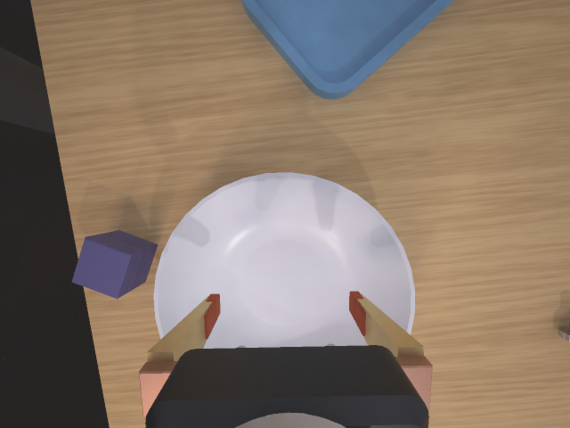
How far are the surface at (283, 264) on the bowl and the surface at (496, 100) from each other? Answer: About 22.7 centimeters.
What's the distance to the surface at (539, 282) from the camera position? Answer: Somewhere near 20.9 centimeters.
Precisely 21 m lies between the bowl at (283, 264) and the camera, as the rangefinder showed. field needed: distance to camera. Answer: About 20.9 centimeters, going by the photo. Is 21 m a typo?
